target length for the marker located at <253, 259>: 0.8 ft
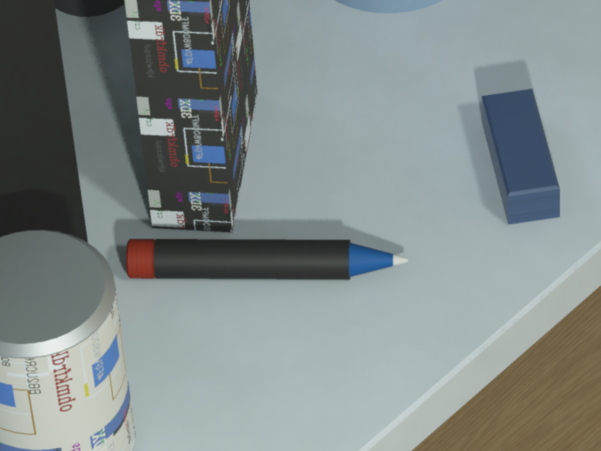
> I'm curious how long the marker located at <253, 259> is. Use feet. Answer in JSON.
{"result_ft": 0.4}
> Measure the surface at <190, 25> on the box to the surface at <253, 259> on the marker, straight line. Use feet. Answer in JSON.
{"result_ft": 0.4}
